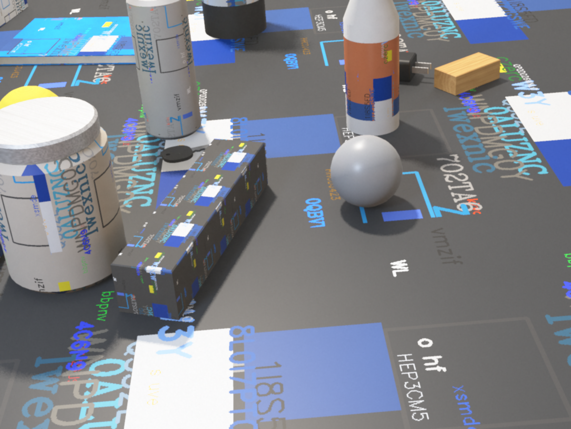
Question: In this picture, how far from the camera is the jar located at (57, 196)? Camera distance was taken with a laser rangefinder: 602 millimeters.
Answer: 602 millimeters.

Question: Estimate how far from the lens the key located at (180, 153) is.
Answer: 820 millimeters.

